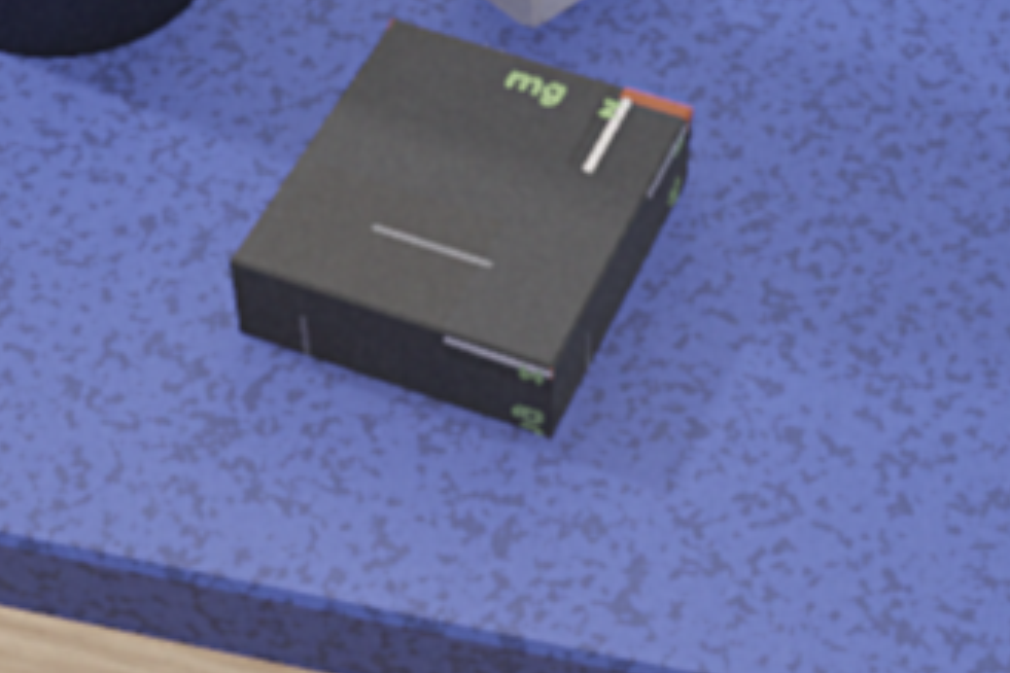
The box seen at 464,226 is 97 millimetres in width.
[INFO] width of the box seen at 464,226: 97 millimetres
